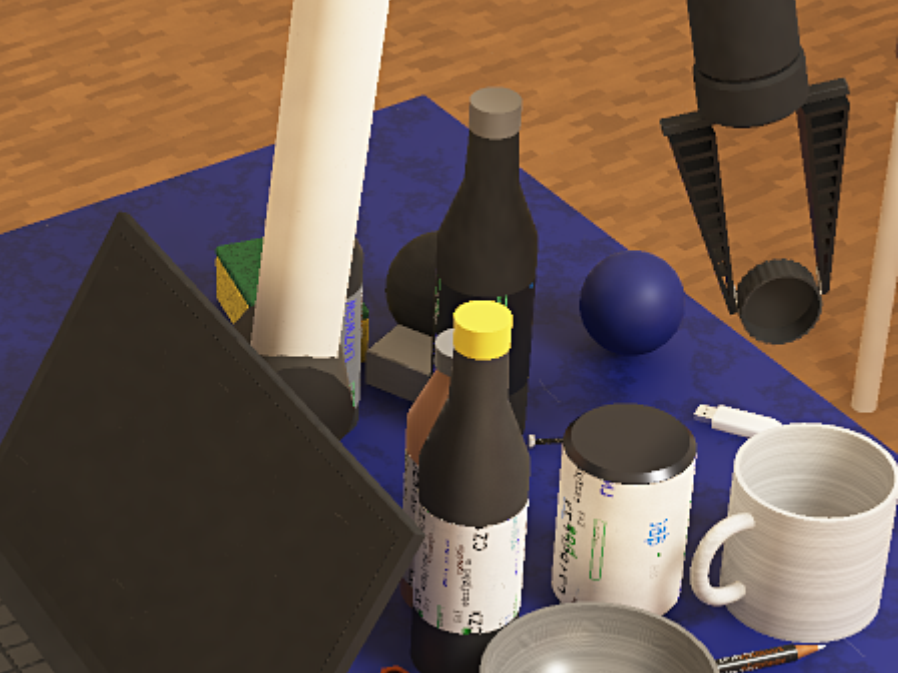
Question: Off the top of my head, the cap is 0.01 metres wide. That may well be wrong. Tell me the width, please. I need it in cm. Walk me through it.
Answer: Distance from the camera ≈ 177.5 cm
Edge pixels: (741, 320), (814, 283)
Size in pixels = √((814 - 741)² + (320 - 283)²) = 82 px
Focal length ≈ 3090 px
Actual size = distance from the camera × size in pixels / focal length = 177.5 × 82 / 3090 = 4.7 cm
